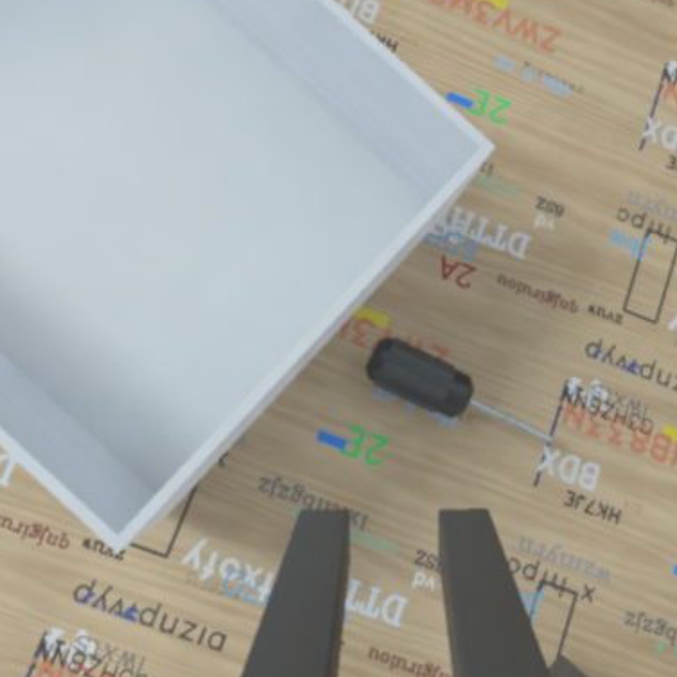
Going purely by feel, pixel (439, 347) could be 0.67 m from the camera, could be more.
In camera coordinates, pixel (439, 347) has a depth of 0.286 m.
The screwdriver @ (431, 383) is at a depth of 0.264 m.
